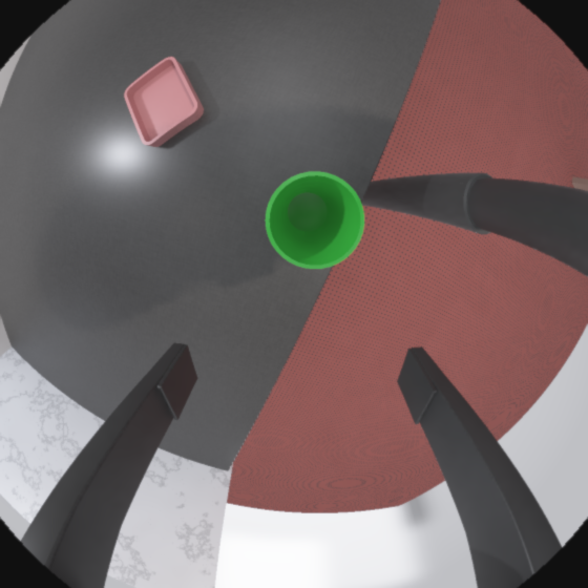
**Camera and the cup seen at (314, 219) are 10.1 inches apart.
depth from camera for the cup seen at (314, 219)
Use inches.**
10.1 inches.

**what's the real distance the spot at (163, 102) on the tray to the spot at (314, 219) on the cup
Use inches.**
Around 10.1 inches.

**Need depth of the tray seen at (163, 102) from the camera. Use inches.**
Around 7.3 inches.

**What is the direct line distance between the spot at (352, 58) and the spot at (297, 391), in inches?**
Around 56 inches.

